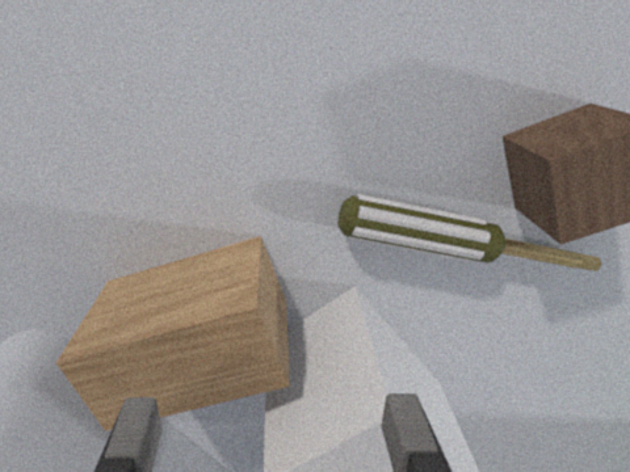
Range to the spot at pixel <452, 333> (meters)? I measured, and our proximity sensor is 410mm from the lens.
0.238
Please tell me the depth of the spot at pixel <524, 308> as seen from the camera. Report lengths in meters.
0.234
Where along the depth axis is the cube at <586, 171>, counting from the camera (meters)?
0.163
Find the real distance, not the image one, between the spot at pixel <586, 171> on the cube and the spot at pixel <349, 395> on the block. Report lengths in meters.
0.117
